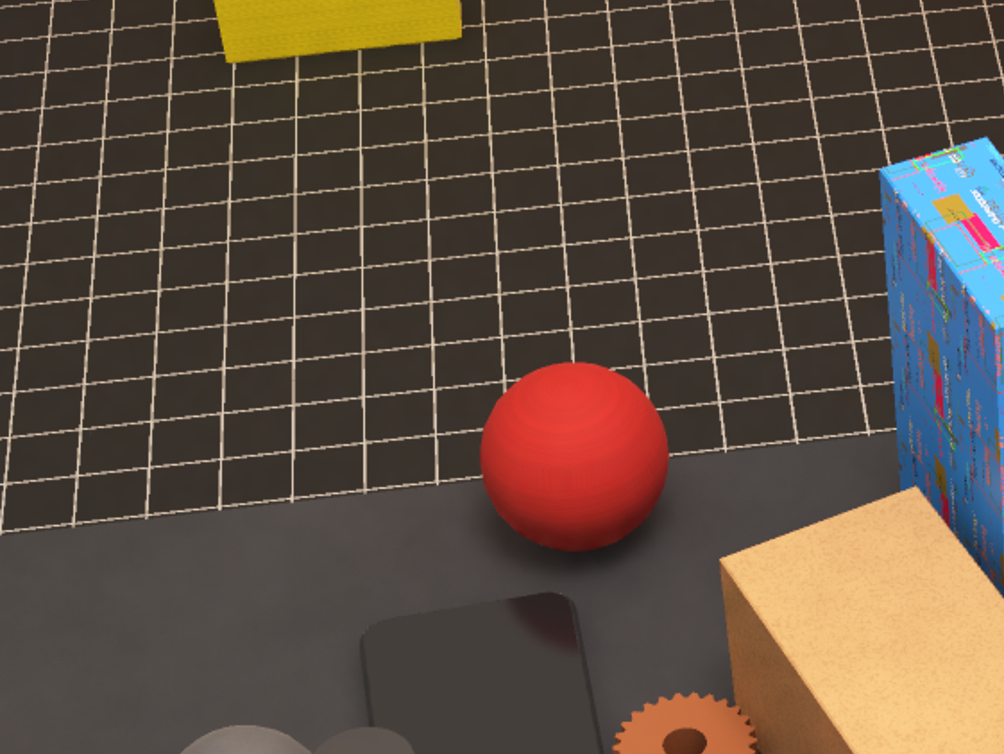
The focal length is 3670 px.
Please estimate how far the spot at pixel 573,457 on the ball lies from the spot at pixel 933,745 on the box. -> 206mm.
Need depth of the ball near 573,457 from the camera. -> 1266mm.
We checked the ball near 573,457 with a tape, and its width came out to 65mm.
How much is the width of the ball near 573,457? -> 65mm.
